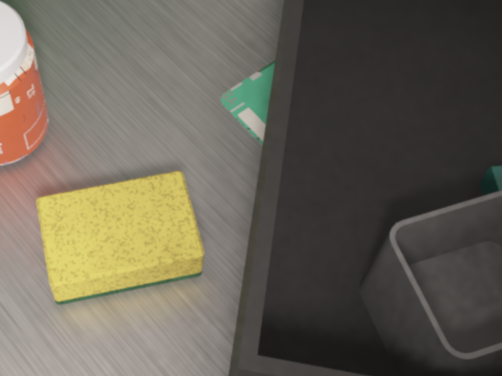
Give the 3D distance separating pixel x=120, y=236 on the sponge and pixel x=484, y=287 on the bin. Around 251 mm.
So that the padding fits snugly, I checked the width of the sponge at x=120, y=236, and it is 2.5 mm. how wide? That 2.5 mm doesn't fit this picture. I'd estimate 101 mm.
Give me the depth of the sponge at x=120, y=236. 527 mm.
